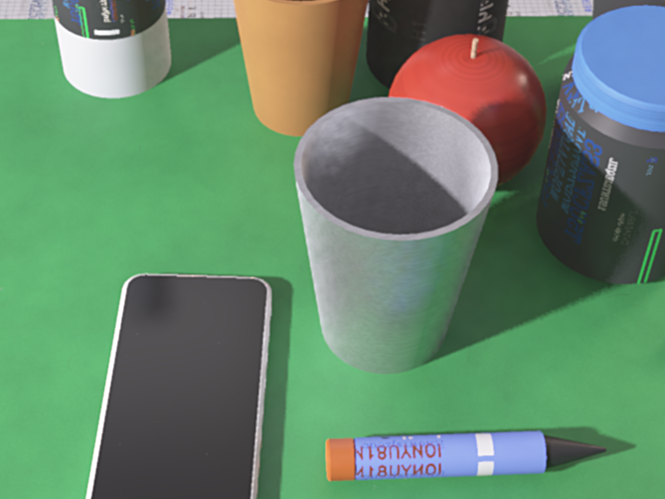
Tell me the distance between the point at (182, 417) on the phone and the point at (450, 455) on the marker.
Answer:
11.8 centimetres
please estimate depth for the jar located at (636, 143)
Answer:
56.7 centimetres
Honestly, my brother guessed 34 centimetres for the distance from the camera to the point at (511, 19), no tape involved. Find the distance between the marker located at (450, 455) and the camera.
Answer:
55.3 centimetres
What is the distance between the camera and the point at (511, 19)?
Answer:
77.6 centimetres
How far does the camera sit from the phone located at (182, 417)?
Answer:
57.3 centimetres
